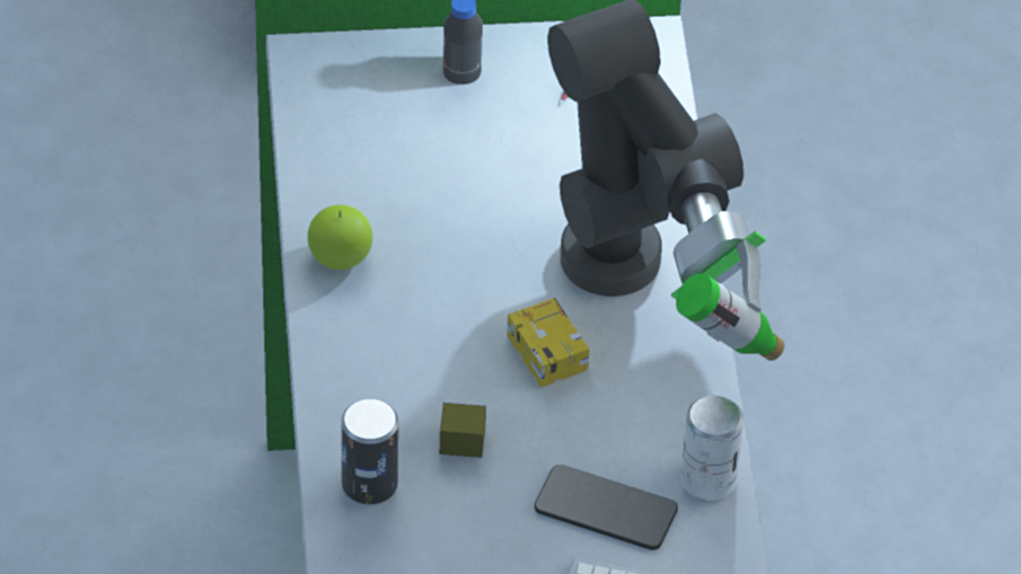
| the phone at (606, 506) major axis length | 0.16 meters |
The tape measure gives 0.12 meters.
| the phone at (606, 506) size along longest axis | 0.12 meters |
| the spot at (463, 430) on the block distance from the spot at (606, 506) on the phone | 0.15 meters |
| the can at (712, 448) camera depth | 3.91 meters |
